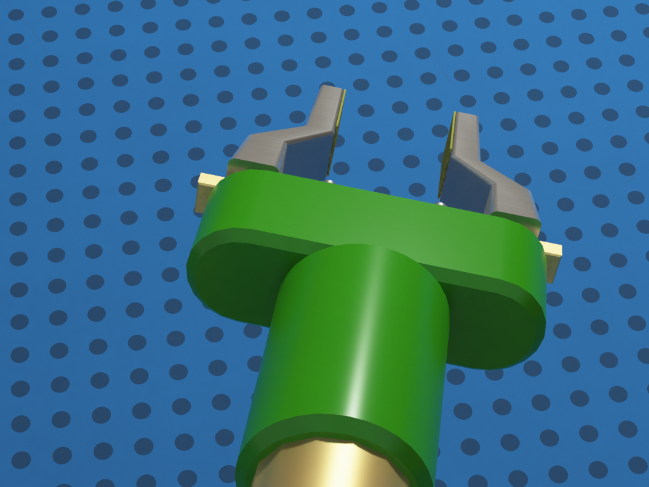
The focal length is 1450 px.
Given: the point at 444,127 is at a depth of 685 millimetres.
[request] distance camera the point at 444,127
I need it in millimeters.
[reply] 685 millimetres
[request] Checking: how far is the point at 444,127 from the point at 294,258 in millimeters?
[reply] 372 millimetres
